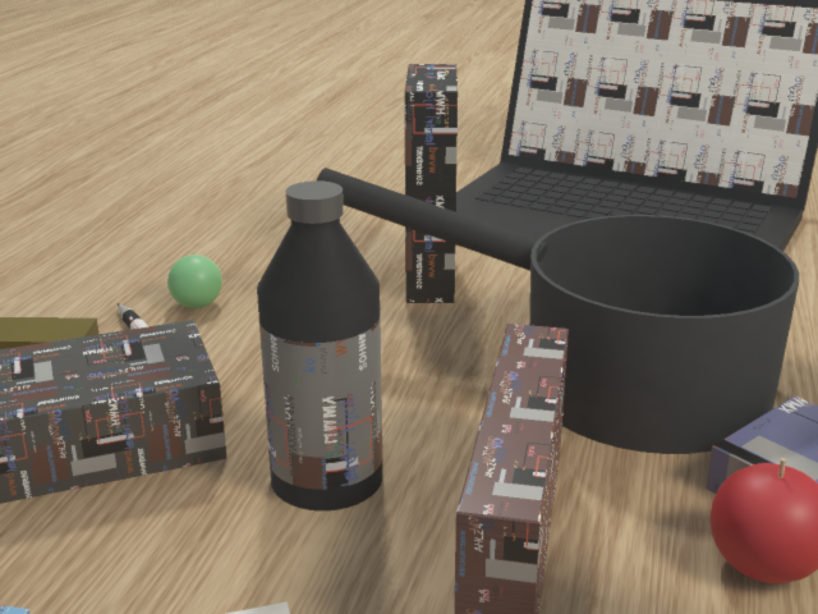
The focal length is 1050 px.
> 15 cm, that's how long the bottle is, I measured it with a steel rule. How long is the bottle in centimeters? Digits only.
15
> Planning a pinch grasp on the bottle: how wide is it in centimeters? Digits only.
5
